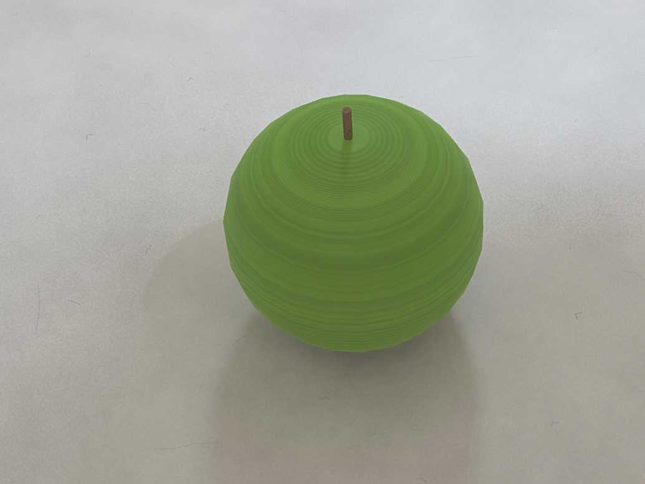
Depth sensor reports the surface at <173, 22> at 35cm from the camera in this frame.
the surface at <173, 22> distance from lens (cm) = 35
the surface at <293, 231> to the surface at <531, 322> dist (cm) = 7
